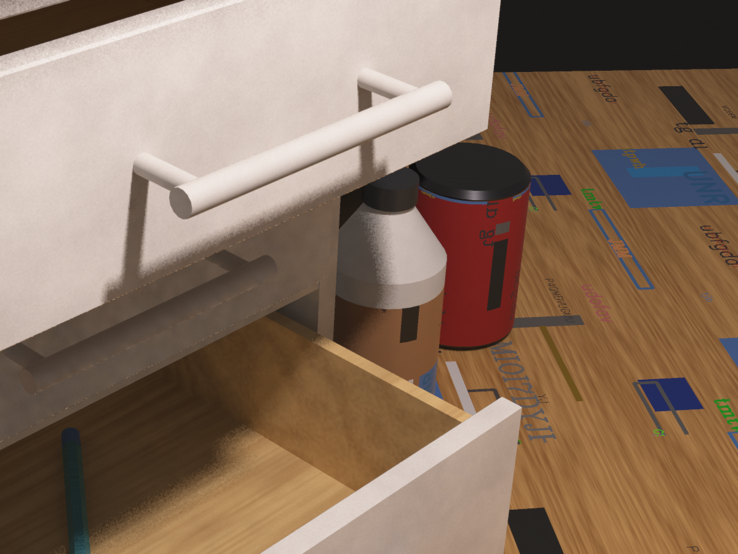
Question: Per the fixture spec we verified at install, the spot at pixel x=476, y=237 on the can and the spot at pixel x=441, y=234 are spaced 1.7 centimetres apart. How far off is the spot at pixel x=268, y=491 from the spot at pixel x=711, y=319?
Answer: 29.3 centimetres.

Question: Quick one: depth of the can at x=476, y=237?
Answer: 76.6 centimetres.

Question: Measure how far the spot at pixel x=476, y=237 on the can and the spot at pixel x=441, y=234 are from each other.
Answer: 1.7 centimetres.

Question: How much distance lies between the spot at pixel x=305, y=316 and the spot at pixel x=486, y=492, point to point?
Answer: 12.2 centimetres.

